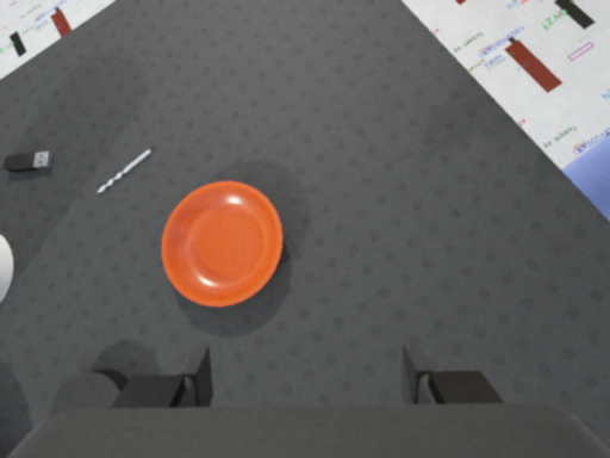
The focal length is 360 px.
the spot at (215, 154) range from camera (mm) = 274
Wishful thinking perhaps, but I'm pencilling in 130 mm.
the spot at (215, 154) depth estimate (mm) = 274
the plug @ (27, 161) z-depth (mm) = 292
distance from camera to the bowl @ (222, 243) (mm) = 253
